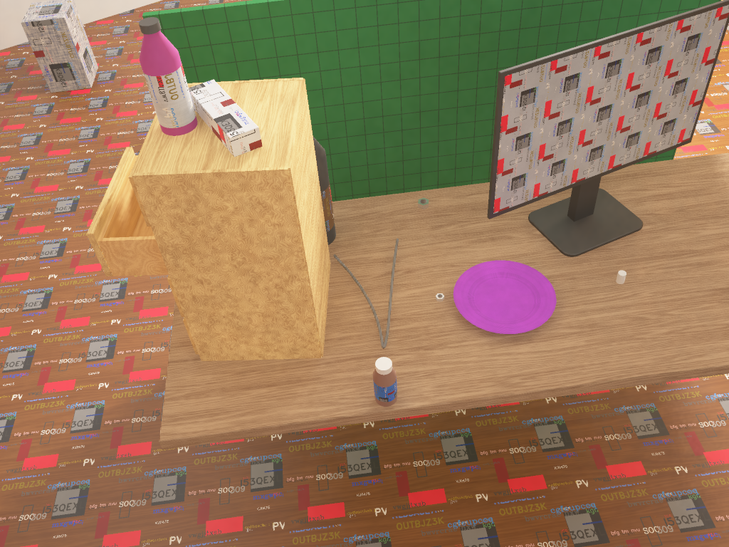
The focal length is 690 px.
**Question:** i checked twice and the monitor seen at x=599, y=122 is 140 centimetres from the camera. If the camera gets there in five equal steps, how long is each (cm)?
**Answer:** 28 centimetres.

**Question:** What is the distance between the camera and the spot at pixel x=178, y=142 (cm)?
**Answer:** 112 centimetres.

